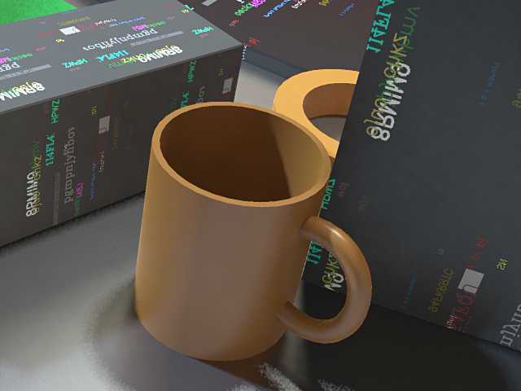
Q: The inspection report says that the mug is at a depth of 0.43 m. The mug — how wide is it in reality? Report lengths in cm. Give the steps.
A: Depth: about 43.0 cm (given)
Opposite edges: (141, 221), (358, 248)
Apparent span = sqrt((358 - 141)^2 + (248 - 221)^2) = 219 px
Focal length: about 880 px
Real span = depth * apparent span / focal length = 43.0 * 219 / 880 = 10.7 cm
